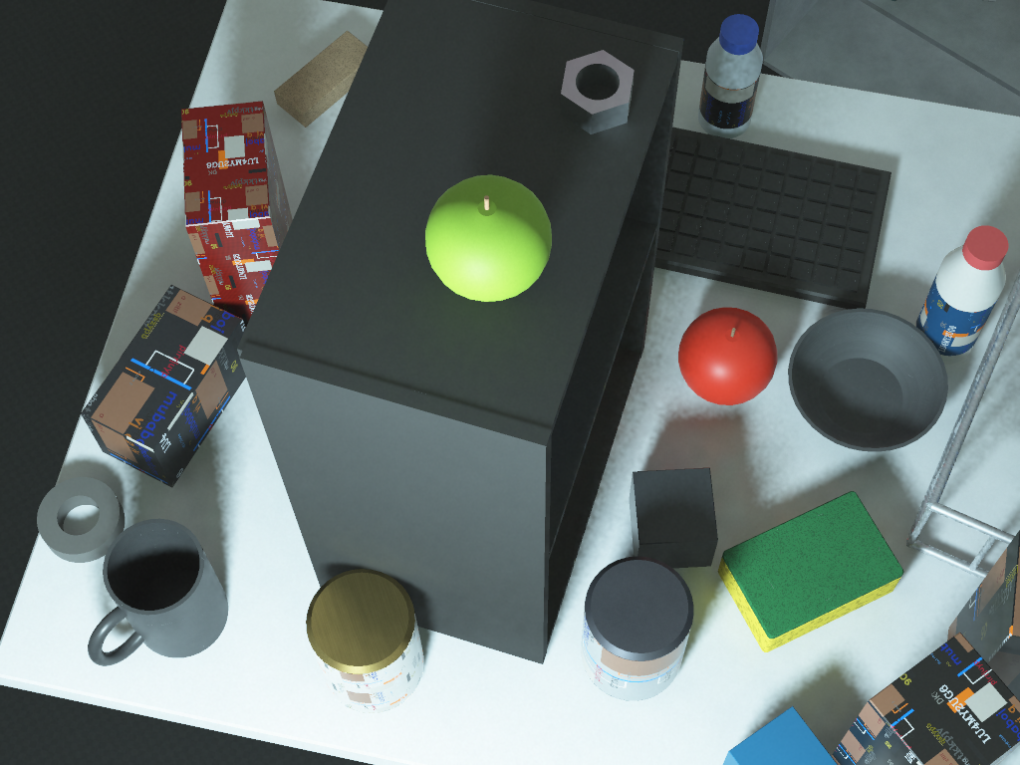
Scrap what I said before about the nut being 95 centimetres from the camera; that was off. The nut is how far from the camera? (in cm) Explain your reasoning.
Real span ≈ 3.9 cm
Edges: (562, 86), (630, 97)
Span in pixels = sqrt((630 - 562)^2 + (97 - 86)^2) = 69 px
Focal length ≈ 1710 px
Depth = focal length * real span / span in pixels = 1710 * 3.9 / 69 = 96.7 cm
